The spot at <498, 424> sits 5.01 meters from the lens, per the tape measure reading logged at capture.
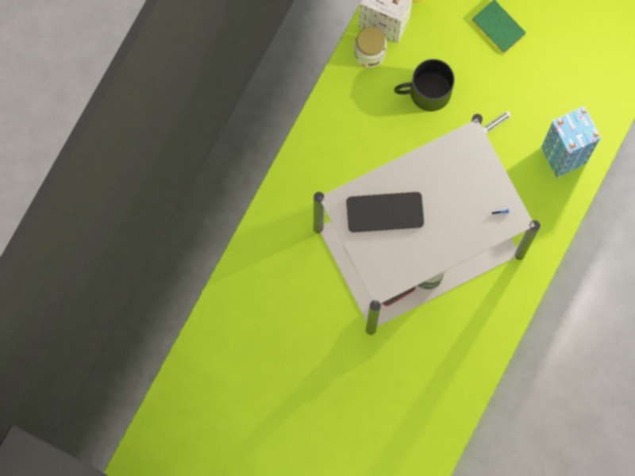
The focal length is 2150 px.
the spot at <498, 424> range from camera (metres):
5.01
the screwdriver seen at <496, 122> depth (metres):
4.31
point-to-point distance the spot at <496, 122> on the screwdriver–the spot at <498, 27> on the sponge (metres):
0.2
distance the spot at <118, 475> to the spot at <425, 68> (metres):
1.01
